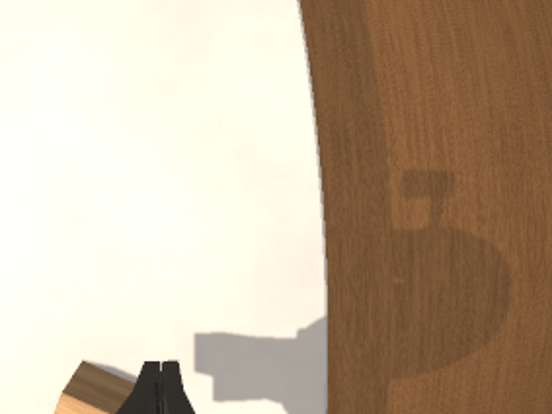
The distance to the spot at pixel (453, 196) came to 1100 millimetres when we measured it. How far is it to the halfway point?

550 millimetres

